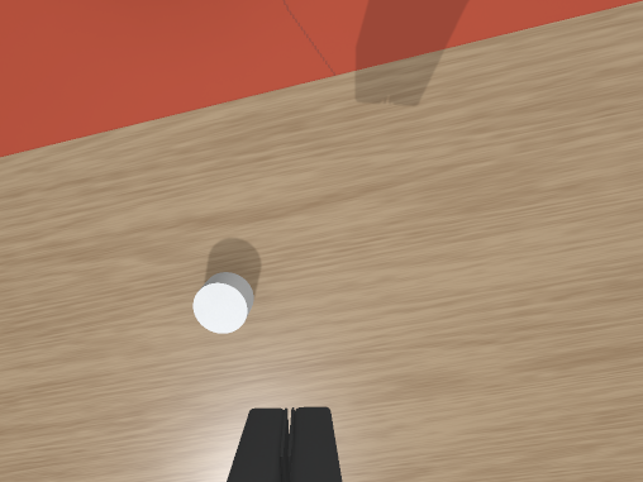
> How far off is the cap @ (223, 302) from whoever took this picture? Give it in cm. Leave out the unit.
19.3
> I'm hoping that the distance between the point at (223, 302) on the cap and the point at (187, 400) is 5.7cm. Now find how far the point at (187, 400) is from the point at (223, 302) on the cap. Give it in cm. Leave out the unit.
6.2
